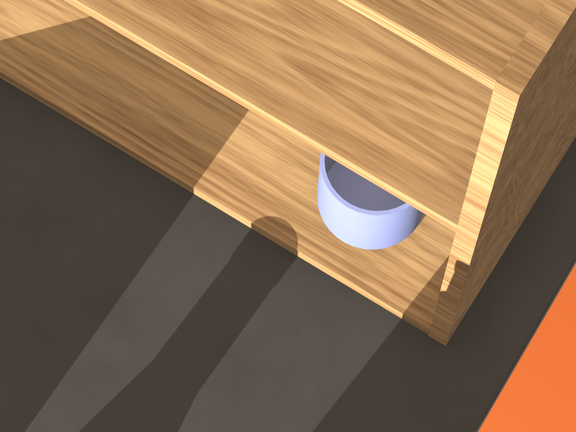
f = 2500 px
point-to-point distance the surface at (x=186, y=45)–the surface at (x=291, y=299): 0.28 m
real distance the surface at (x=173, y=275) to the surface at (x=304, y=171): 0.12 m
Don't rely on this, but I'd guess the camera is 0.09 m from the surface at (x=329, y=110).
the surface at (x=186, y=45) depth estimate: 1.49 m
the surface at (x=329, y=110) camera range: 1.48 m
